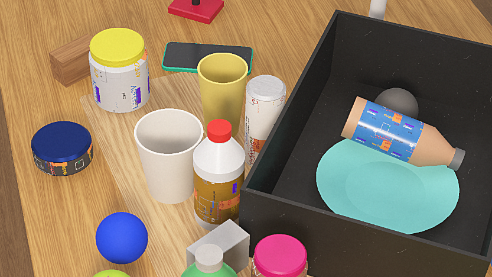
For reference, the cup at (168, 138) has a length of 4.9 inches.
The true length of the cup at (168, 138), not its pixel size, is 4.9 inches.
